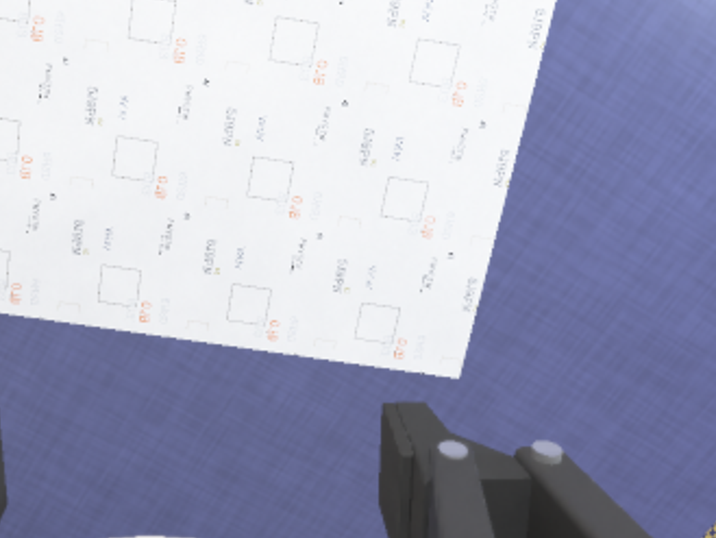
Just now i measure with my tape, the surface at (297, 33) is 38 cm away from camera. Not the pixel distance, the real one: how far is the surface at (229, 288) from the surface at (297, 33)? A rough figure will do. 14 cm.
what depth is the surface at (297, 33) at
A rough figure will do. 38 cm.
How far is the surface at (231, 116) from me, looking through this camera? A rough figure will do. 39 cm.
